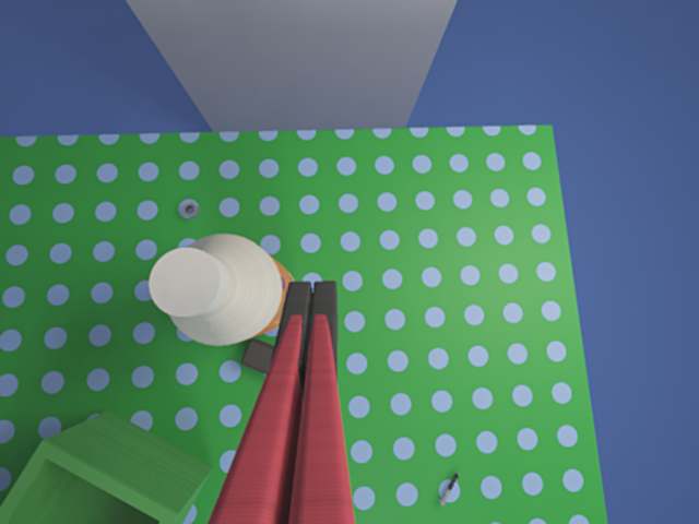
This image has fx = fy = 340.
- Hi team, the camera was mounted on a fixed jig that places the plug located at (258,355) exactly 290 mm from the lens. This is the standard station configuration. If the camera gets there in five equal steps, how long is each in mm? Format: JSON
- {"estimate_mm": 58}
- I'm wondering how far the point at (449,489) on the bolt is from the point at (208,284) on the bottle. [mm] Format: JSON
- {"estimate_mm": 278}
